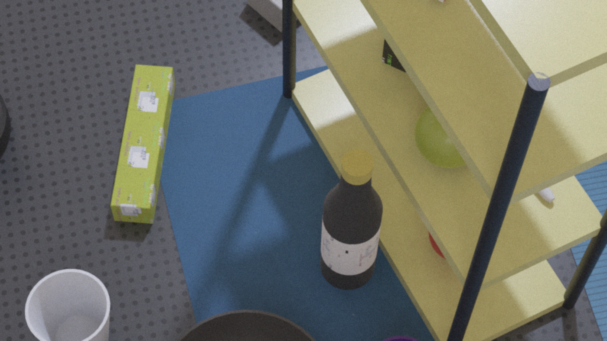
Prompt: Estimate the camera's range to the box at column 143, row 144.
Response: 1.4m.

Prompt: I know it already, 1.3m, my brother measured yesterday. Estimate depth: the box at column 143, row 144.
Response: 1.3m.

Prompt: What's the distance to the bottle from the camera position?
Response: 1.1m.

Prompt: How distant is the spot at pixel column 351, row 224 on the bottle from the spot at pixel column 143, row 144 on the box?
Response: 0.3m.

